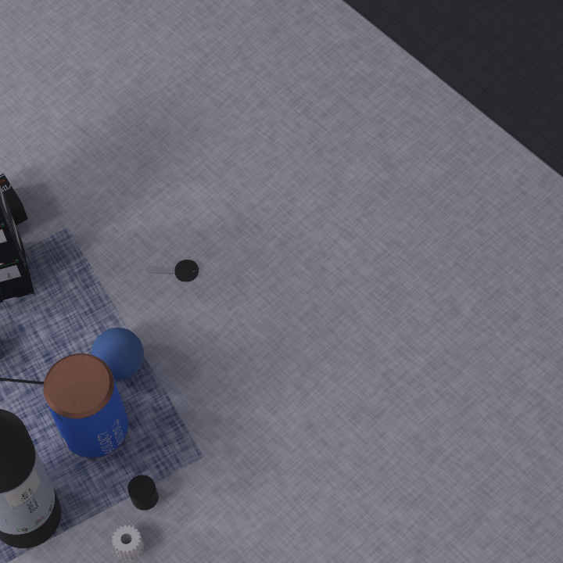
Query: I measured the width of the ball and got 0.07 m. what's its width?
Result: From what you told me, 0.07 m.
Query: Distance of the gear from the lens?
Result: It's 2.89 m away.
